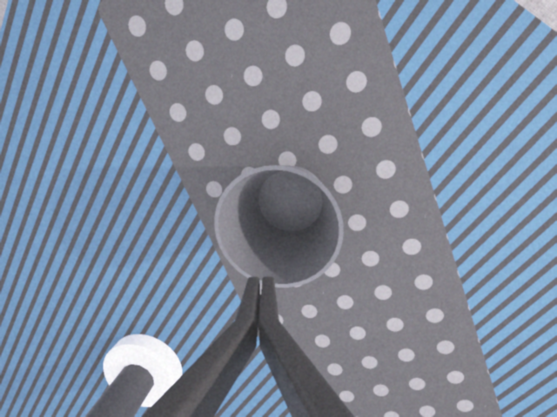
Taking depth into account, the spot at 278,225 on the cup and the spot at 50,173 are 0.24 metres apart.
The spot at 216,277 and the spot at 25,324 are 0.27 metres apart.
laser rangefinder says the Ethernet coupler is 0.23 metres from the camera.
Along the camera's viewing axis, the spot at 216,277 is 0.33 metres out.
